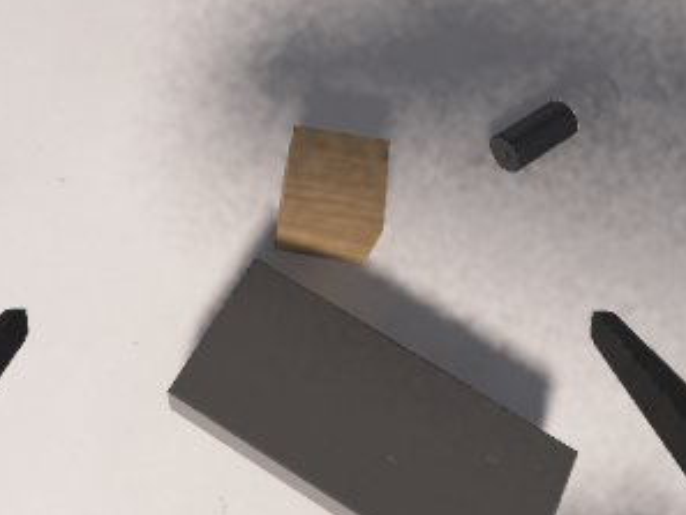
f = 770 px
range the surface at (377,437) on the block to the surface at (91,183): 11.9 centimetres
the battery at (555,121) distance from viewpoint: 26.3 centimetres
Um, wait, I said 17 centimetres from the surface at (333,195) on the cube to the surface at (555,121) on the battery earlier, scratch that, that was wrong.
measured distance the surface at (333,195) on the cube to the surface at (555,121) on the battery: 8.9 centimetres
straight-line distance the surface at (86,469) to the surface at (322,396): 6.9 centimetres
